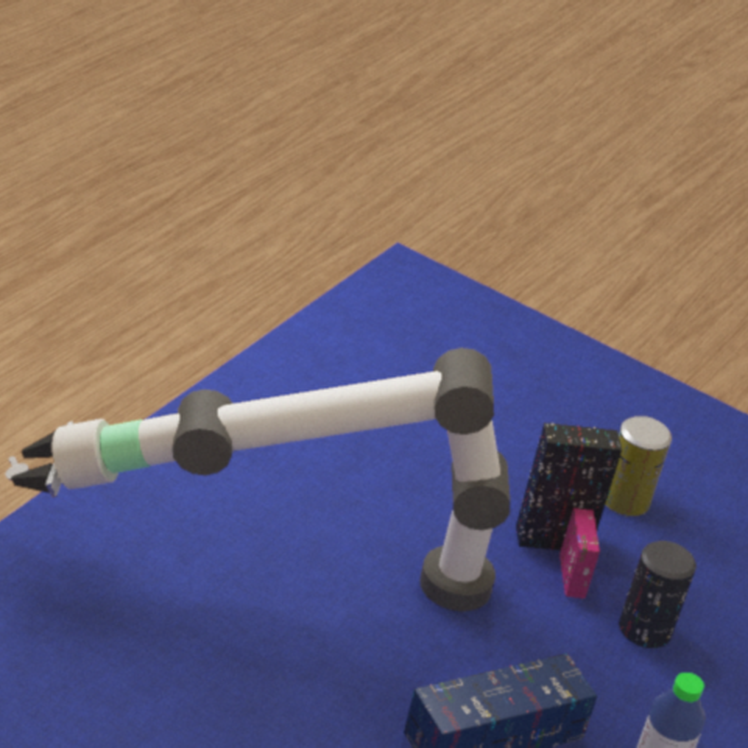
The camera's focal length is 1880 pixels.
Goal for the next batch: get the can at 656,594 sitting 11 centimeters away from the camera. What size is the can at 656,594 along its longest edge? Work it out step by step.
Distance from the camera: about 224.2 cm
Edges: (640, 646), (674, 544)
Size in the image = sqrt((674 - 640)^2 + (646 - 544)^2) = 108 px
Real size = distance from the camera * size in the image / focal length = 224.2 * 108 / 1880 = 12.9 cm
